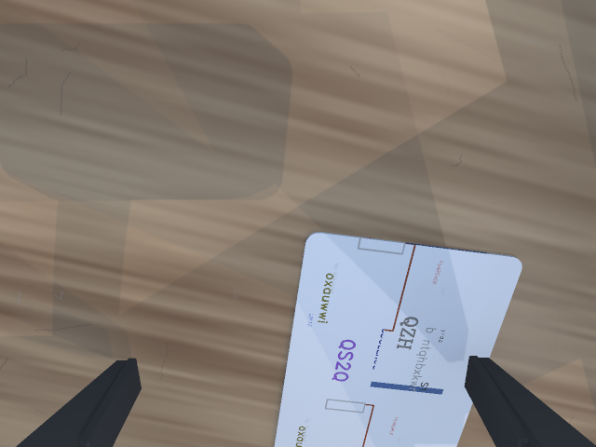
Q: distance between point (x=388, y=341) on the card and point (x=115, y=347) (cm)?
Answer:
About 7.4 cm.
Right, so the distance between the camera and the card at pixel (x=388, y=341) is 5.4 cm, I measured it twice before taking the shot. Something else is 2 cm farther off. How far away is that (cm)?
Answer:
Going by the figure you gave, it's 7.4 cm.
